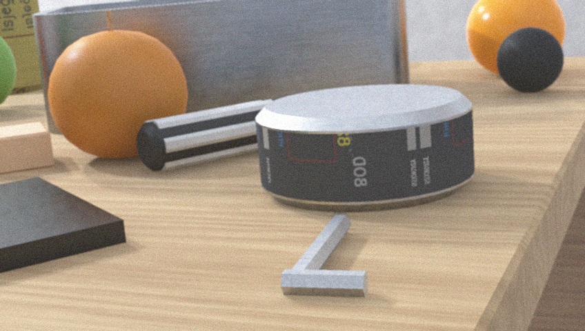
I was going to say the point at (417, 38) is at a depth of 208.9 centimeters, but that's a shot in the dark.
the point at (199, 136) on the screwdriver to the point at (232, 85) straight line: 13.1 centimeters
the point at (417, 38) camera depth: 348.9 centimeters
